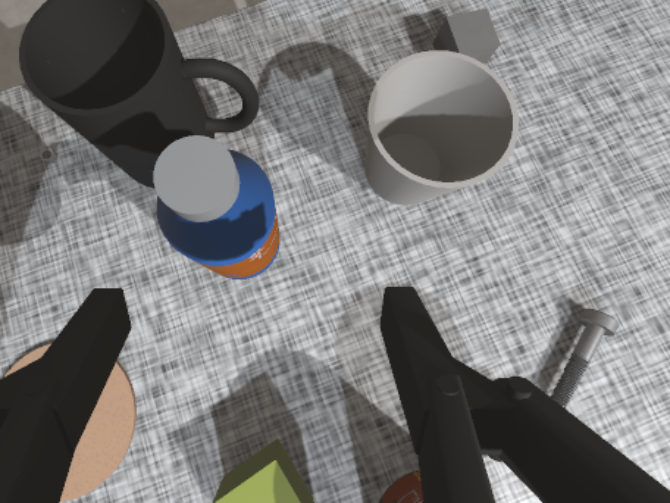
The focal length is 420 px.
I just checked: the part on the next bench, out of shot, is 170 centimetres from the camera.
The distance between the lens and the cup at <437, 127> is 29 centimetres.
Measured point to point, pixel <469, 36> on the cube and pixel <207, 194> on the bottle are 24 centimetres apart.
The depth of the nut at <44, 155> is 27 centimetres.
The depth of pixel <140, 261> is 27 centimetres.
